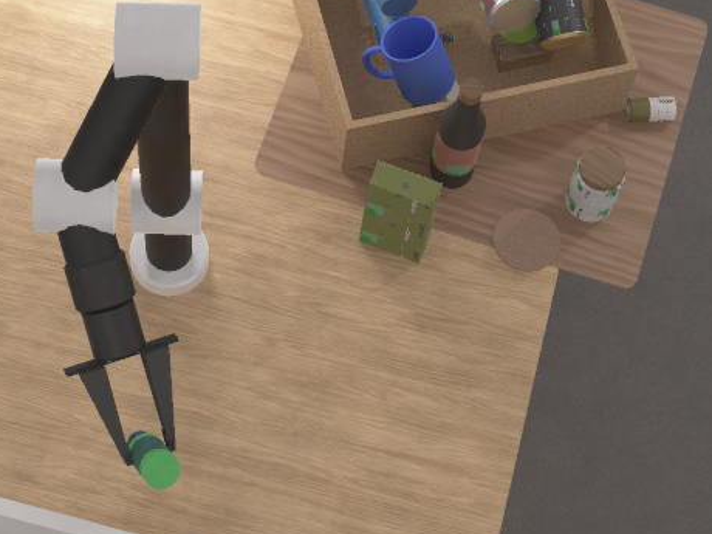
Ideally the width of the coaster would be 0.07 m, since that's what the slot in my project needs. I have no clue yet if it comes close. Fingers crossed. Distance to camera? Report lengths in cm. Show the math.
True size ≈ 8.6 cm
Endpoints: (498, 226), (556, 255)
Size in the image = √((556 − 498)² + (255 − 226)²) = 65 px
Focal length ≈ 1980 px
Distance from the camera = focal length × true size / size in the image = 1980 × 8.6 / 65 = 262.0 cm
